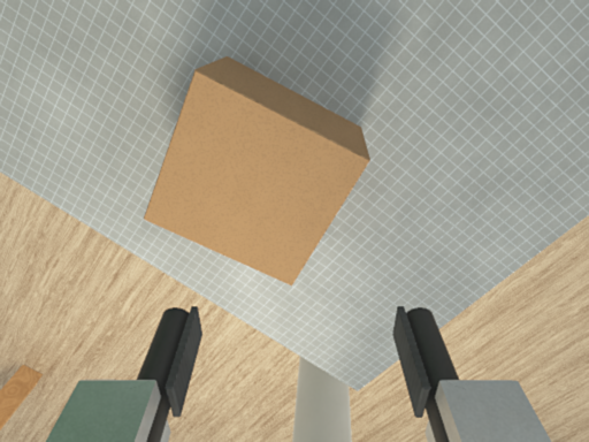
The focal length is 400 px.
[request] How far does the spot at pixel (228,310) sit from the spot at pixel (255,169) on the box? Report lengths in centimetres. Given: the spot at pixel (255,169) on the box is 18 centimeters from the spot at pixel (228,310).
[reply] 18 centimeters.
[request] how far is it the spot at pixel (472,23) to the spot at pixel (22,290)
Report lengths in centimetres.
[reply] Approximately 129.3 centimeters.
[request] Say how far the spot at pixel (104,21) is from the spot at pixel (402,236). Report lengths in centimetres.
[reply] Approximately 25.3 centimeters.
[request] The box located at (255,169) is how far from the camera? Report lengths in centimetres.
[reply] Approximately 21.6 centimeters.
